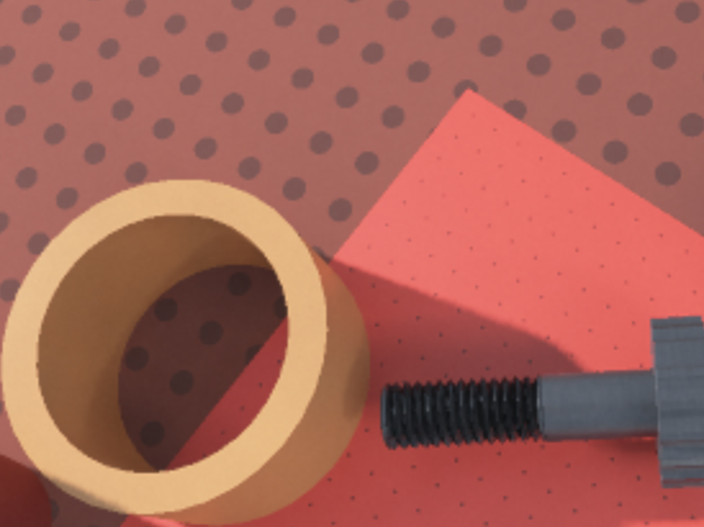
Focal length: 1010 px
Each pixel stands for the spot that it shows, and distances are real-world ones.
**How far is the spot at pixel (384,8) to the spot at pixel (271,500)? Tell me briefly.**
Straight line: 17.8cm.

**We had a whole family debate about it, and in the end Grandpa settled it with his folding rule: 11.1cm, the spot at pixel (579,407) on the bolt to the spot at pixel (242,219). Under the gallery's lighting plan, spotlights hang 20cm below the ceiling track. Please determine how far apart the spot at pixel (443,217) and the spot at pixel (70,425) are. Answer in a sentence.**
It comes to 13.2cm.

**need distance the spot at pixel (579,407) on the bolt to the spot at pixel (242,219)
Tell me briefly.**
11.1cm

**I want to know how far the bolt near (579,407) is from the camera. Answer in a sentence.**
The depth is 27.3cm.

